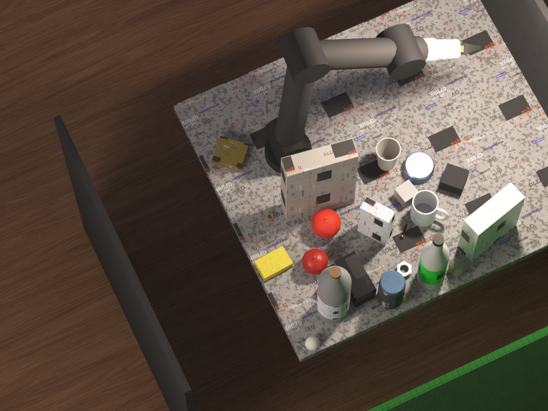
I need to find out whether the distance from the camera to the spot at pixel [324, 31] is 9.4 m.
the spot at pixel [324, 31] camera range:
6.4 m
